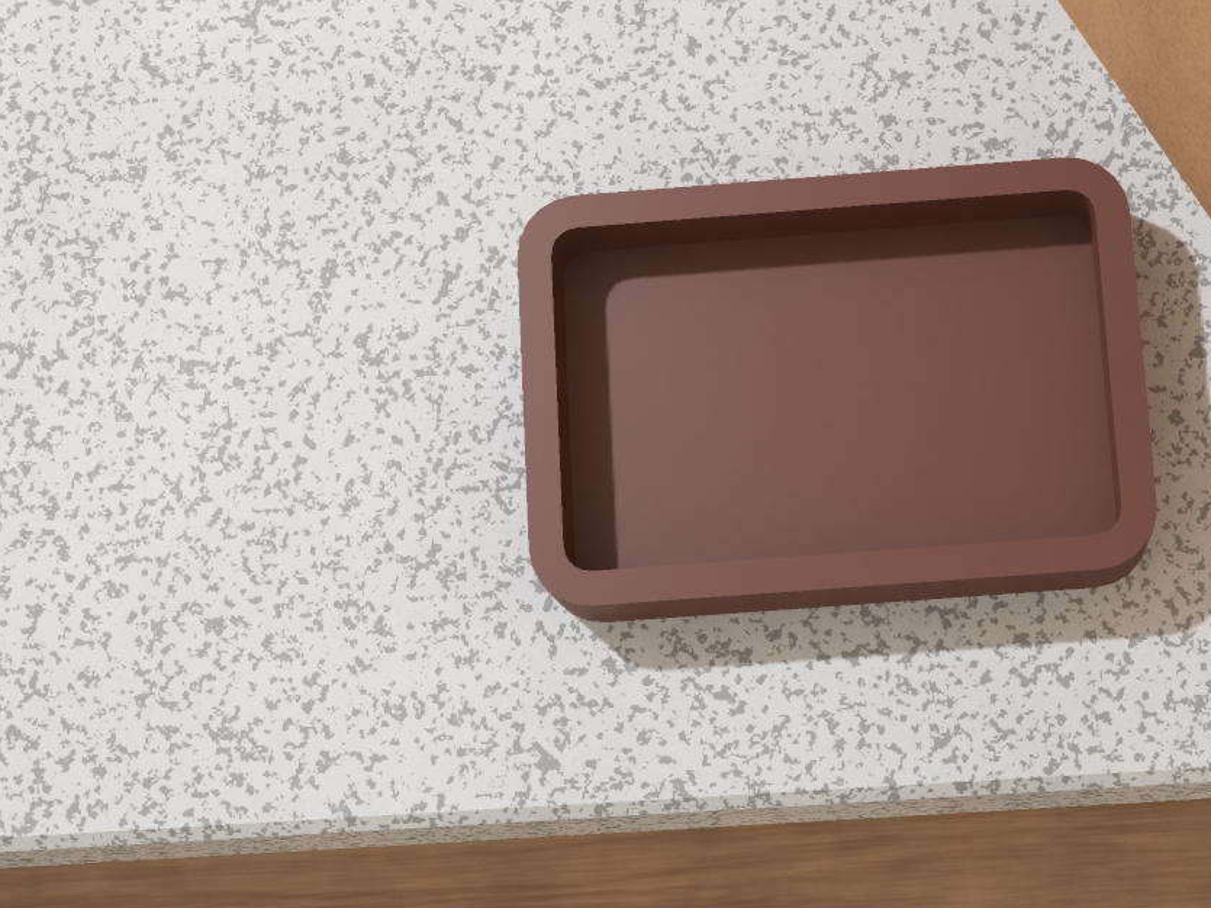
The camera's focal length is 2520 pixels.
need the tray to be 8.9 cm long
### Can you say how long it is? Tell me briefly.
9.3 cm end to end.

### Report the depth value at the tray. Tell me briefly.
Estimated at 38.9 cm.

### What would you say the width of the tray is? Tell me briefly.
roughly 6.5 cm

